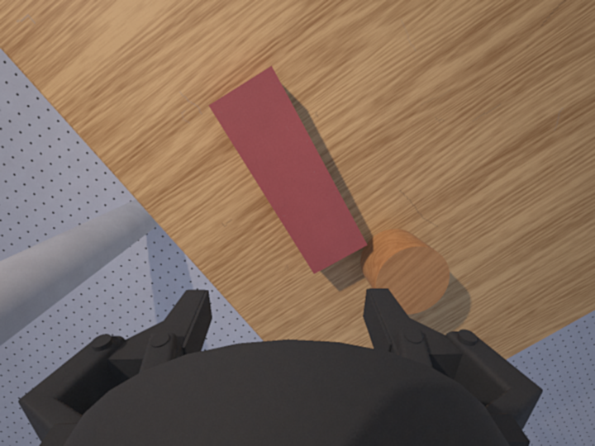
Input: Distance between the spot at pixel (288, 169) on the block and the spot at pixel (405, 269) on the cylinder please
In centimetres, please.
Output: That's roughly 8.3 centimeters.
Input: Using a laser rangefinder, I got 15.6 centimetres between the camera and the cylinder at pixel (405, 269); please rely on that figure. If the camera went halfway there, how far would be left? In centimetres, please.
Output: Going by the figure you gave, it's 7.8 centimeters.
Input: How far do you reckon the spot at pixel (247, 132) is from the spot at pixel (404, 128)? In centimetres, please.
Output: Straight line: 8.9 centimeters.
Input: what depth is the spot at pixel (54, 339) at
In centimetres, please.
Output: It's 98.2 centimeters away.
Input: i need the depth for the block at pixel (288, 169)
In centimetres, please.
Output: Depth: 14.8 centimeters.
